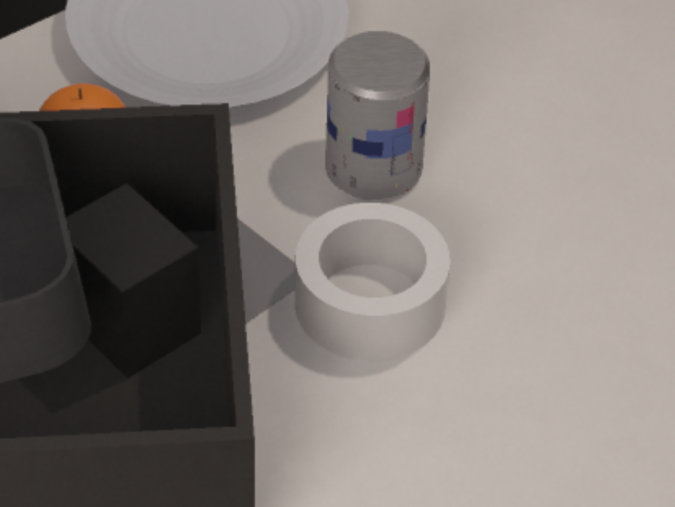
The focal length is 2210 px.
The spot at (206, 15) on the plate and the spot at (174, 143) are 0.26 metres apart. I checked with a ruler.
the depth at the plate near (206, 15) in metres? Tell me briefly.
Depth: 1.79 metres.
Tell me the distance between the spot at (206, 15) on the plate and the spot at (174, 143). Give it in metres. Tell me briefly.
Straight line: 0.26 metres.
